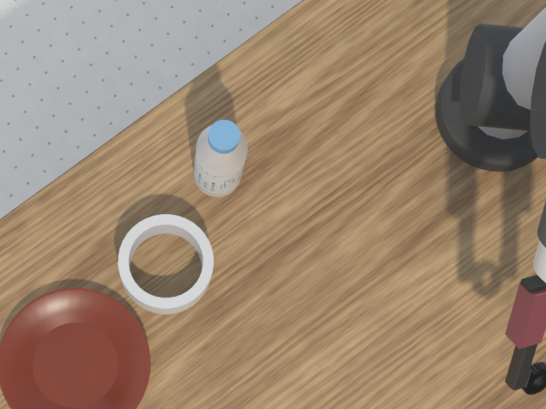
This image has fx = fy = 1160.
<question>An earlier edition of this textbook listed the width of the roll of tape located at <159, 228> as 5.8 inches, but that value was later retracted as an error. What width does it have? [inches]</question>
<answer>about 3.8 inches</answer>
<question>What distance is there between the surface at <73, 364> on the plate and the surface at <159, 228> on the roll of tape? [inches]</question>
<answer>about 6.6 inches</answer>
